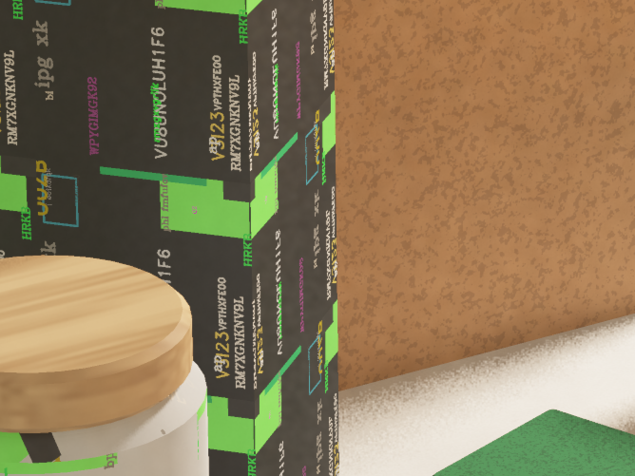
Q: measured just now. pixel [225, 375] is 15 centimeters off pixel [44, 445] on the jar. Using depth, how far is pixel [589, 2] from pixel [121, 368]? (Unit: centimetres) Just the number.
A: 36
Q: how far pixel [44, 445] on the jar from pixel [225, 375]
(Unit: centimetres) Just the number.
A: 15
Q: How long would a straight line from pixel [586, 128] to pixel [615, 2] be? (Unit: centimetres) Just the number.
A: 4
